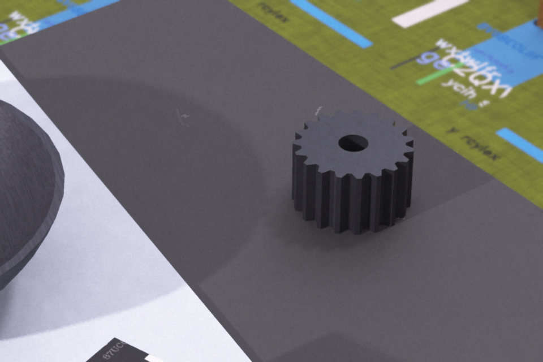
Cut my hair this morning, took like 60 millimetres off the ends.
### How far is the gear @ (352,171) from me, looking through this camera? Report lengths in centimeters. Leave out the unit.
62.4

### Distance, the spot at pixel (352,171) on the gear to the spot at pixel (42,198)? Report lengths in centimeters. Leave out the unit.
10.4

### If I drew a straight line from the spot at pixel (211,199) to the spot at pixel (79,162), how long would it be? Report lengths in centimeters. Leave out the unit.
5.2

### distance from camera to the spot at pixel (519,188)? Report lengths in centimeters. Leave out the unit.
202.3

